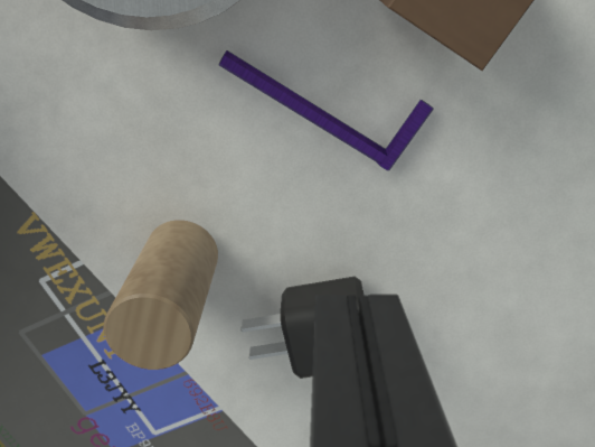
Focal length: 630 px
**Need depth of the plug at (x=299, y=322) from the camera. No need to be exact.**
Approximately 22 centimetres.

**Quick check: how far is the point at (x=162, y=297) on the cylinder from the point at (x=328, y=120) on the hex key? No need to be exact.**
Somewhere around 8 centimetres.

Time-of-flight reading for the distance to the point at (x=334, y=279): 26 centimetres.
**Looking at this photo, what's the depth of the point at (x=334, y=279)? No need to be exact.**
The answer is 26 centimetres.

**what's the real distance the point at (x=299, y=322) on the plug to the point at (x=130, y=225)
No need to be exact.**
Straight line: 8 centimetres.

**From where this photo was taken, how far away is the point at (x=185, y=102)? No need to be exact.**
24 centimetres.

